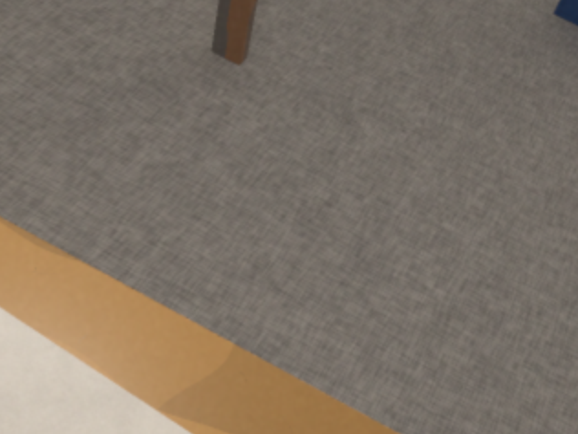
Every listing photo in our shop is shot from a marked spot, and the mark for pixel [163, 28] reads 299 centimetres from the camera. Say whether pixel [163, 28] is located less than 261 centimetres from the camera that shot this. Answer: No
